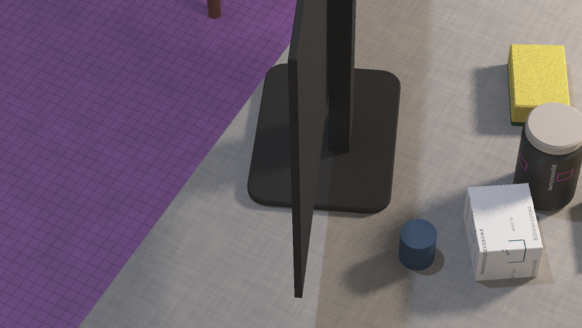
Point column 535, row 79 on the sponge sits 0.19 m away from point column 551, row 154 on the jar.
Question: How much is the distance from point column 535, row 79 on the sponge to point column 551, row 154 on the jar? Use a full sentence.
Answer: The 3D distance between point column 535, row 79 on the sponge and point column 551, row 154 on the jar comes to 0.19 m.

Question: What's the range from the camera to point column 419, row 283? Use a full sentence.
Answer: The range from the camera to point column 419, row 283 is 1.66 m.

